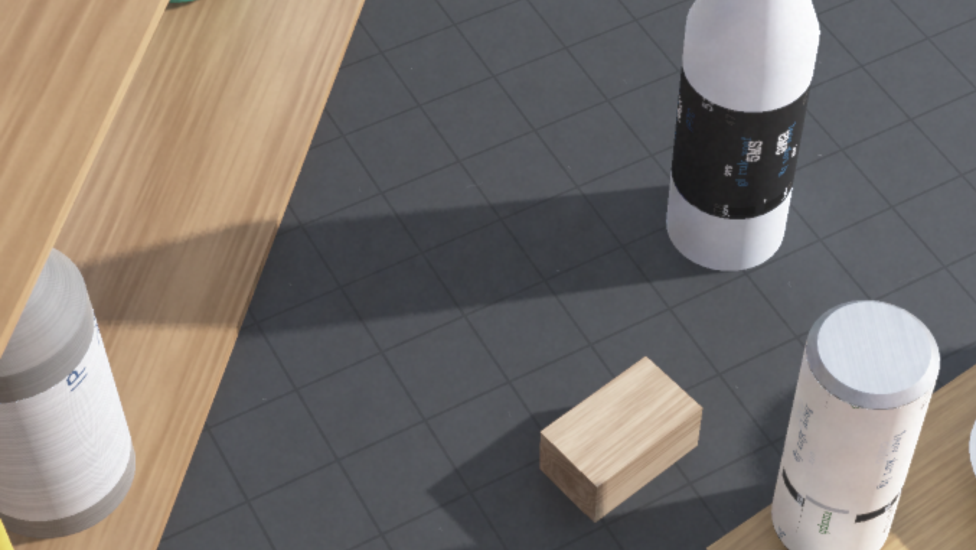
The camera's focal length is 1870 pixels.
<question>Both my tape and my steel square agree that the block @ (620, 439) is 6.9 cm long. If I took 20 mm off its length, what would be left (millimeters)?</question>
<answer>49 mm.</answer>
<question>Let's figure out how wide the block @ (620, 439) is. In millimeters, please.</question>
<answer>About 44 mm.</answer>
